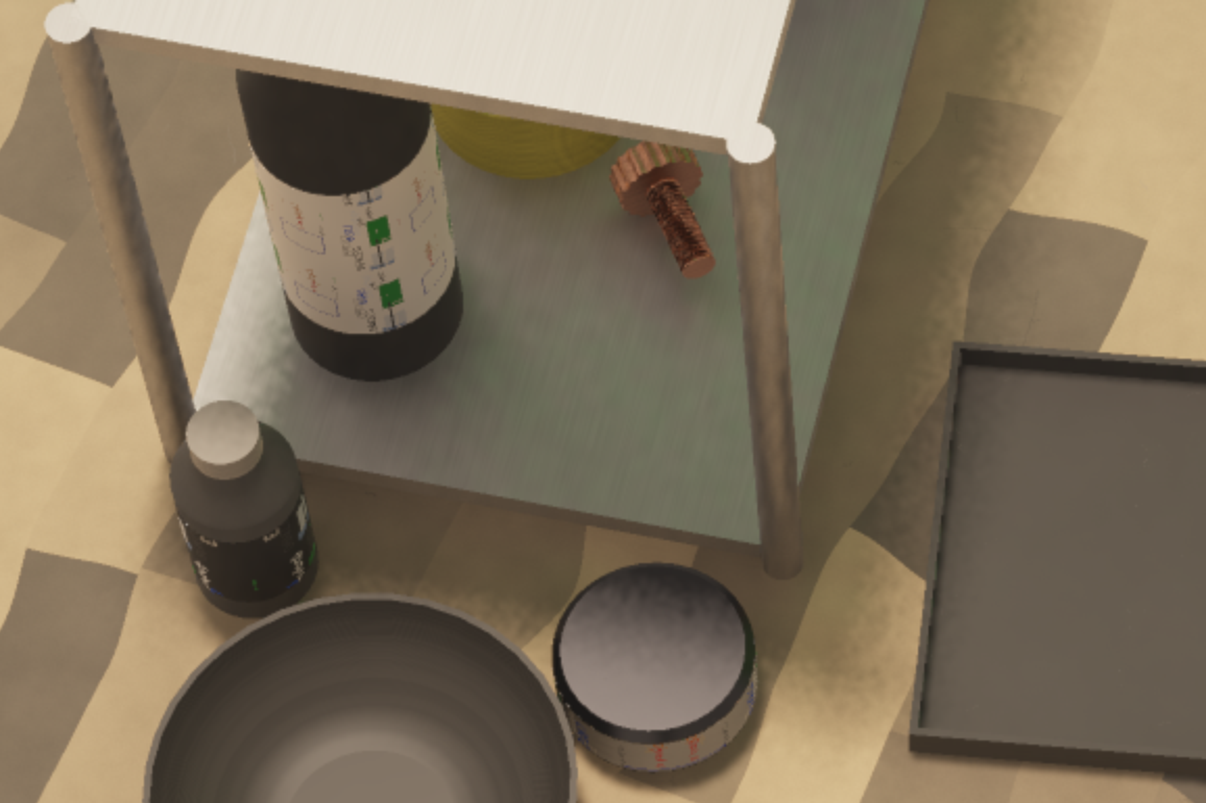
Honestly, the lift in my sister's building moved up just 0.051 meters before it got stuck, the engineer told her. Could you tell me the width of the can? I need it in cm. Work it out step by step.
Depth ~ 226.0 cm
Edge pixels: (553, 667), (756, 667)
Size in the image = 756 - 553 = 203 px
Focal length ~ 5450 px
True size = depth * size in the image / focal length = 226.0 * 203 / 5450 = 8.4 cm
